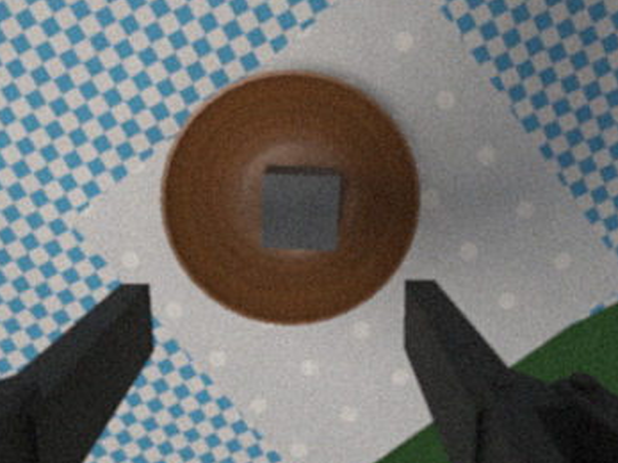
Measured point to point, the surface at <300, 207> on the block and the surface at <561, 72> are 211 mm apart.
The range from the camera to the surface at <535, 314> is 407 mm.
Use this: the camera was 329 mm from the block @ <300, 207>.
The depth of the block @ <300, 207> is 329 mm.
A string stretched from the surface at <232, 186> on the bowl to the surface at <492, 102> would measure 195 mm.
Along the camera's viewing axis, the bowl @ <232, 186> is 373 mm out.
